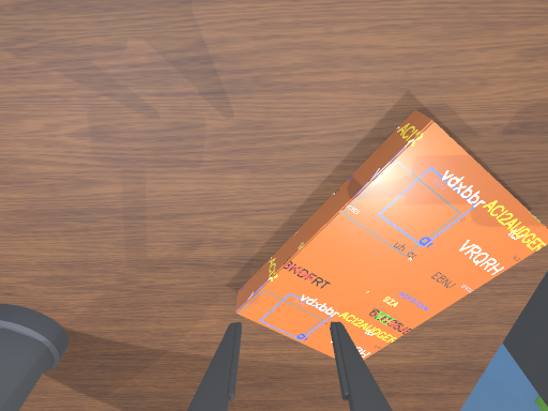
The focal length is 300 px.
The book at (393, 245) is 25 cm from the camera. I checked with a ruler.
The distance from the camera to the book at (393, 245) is 25 cm.
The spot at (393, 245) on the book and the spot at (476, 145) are 10.2 cm apart.
